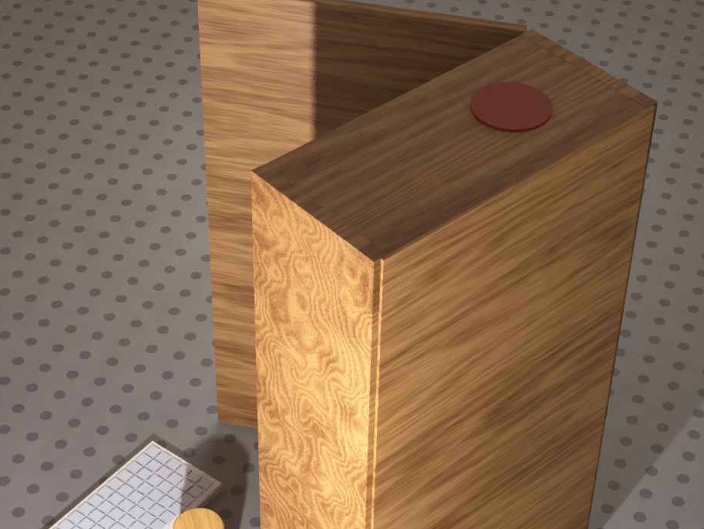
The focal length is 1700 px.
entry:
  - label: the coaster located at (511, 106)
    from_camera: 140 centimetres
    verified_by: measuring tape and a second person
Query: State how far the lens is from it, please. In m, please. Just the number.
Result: 1.4
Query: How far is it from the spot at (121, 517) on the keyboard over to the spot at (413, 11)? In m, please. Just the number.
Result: 0.64
